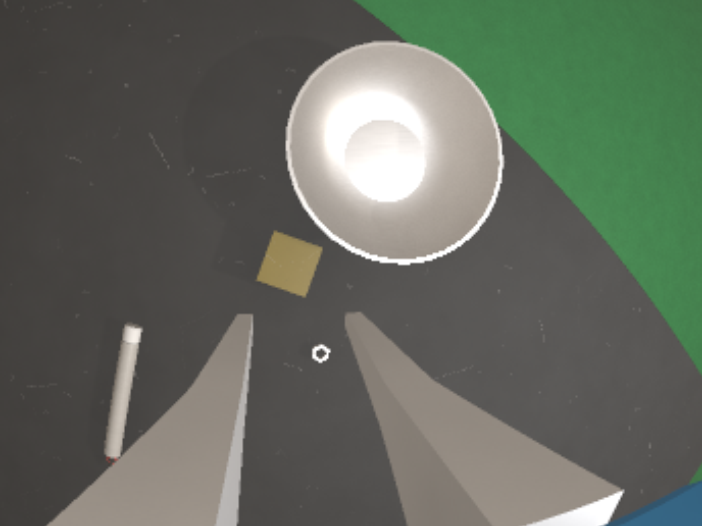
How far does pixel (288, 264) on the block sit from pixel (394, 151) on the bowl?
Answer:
Estimated: 13 centimetres.
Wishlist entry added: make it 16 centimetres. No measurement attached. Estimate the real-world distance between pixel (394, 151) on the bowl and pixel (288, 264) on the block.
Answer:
~13 centimetres
